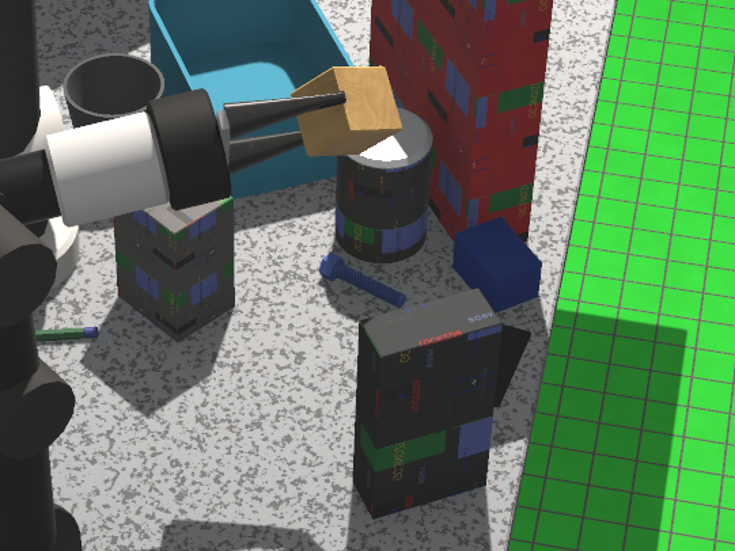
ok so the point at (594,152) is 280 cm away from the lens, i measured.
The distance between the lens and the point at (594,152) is 280 cm.
